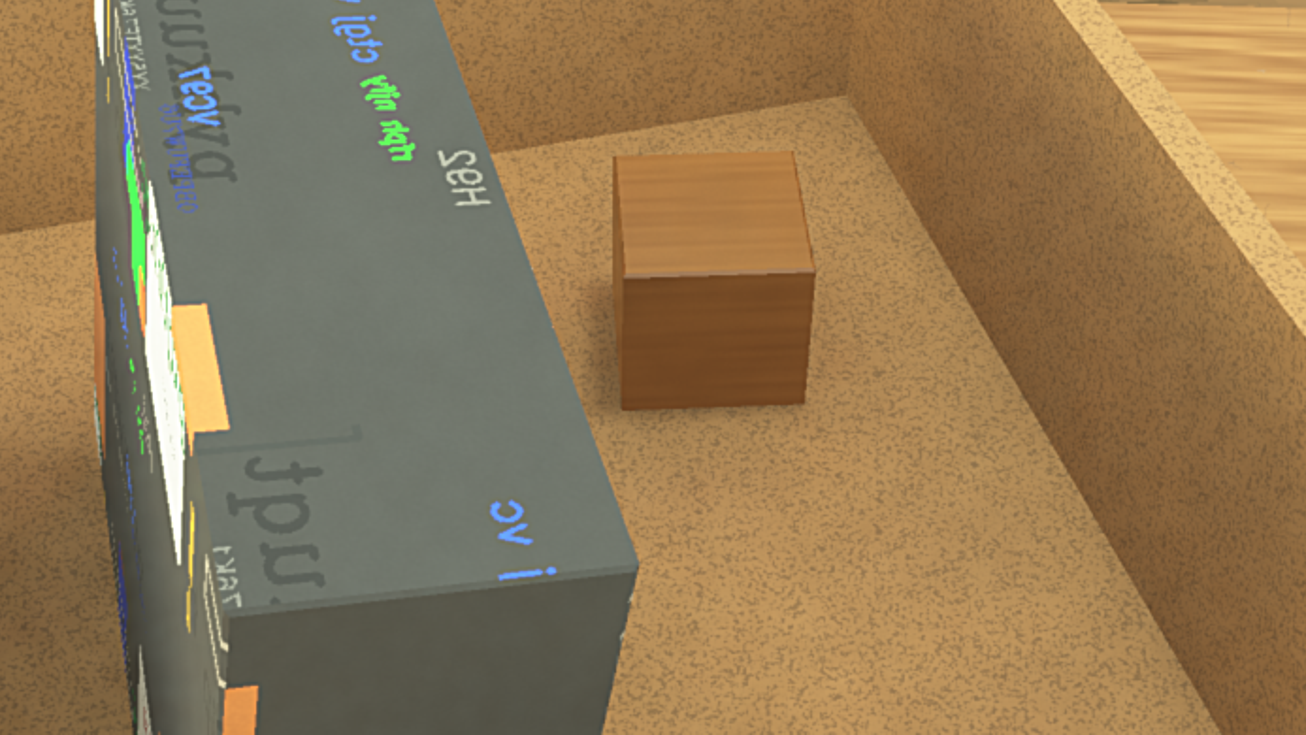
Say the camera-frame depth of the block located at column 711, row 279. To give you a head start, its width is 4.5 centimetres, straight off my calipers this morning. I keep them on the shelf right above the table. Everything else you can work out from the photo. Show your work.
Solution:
True size ≈ 4.5 cm, as given
Opposite edges: (612, 283), (814, 277)
Size in pixels = √((814 - 612)² + (283 - 277)²) = 202 px
Focal length ≈ 2170 px
Distance = focal length · true size / size in pixels = 2170 · 4.5 / 202 = 48.3 cm
